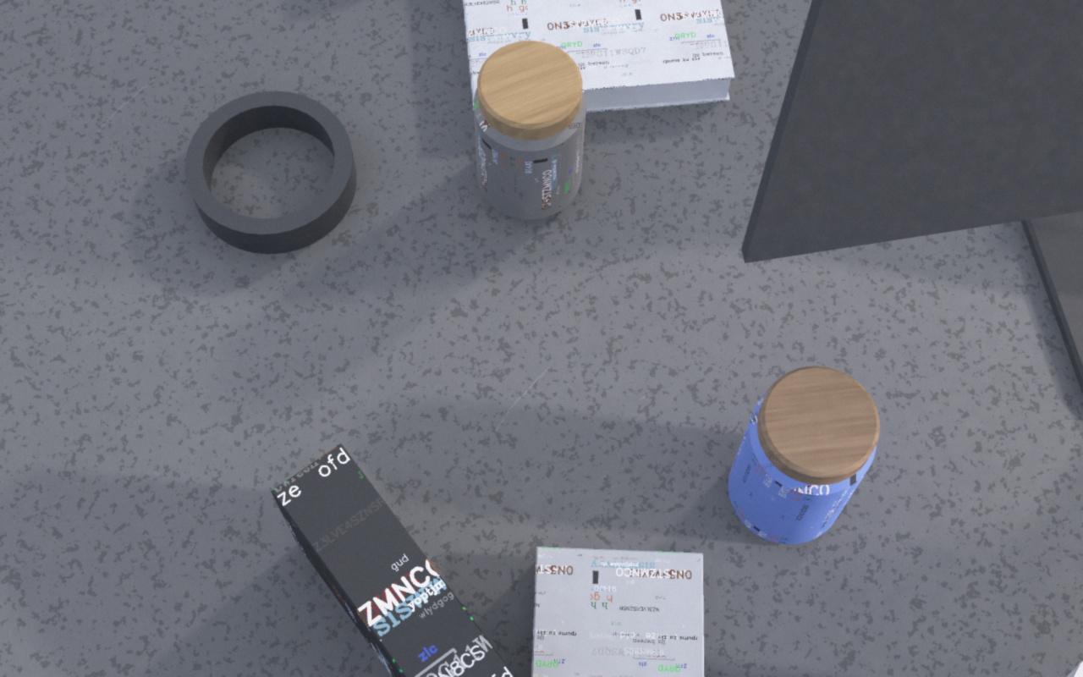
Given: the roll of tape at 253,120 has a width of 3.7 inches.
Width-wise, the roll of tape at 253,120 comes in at 3.7 inches.
